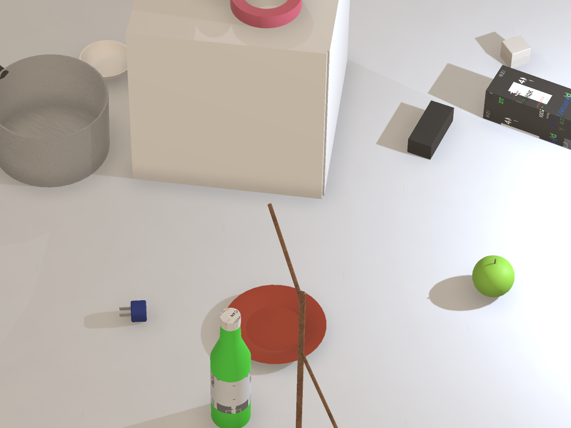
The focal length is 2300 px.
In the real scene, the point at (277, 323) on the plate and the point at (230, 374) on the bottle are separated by 0.25 meters, point to point.
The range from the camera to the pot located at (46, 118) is 3.9 meters.
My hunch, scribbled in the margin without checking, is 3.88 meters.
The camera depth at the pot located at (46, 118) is 3.9 meters.
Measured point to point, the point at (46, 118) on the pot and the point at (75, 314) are 0.44 meters apart.
